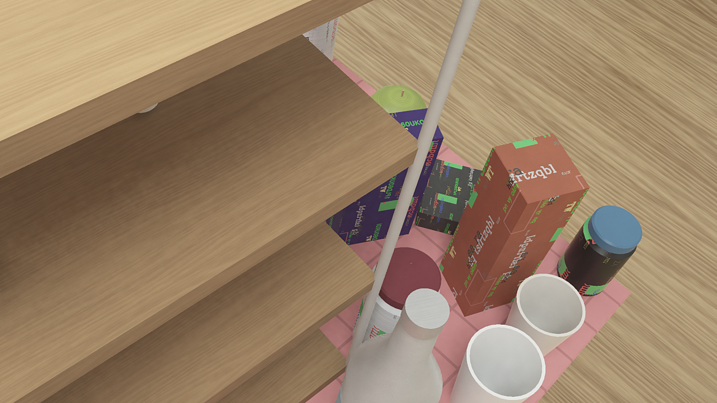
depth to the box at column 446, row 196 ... 91.6 centimetres
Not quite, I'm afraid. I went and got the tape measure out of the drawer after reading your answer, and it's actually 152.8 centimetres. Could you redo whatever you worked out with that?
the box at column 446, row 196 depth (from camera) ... 152.8 centimetres
